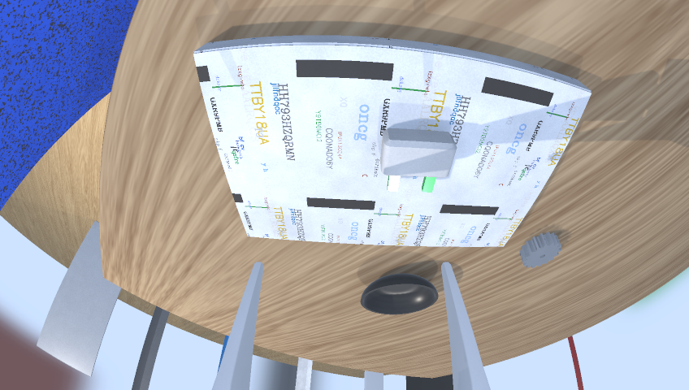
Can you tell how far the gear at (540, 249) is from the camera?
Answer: 237 mm or so.
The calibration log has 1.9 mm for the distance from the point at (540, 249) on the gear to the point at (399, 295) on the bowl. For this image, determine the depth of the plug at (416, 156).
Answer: Its depth is about 143 mm.
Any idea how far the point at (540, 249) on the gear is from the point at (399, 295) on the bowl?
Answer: That 1.9 mm doesn't fit this picture. I'd estimate 174 mm.
